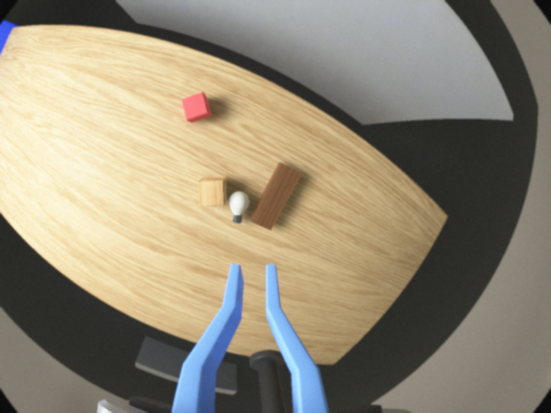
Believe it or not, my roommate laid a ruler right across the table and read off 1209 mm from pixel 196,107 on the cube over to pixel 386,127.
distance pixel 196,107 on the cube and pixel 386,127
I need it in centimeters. 120.9
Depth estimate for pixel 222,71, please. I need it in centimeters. 25.7
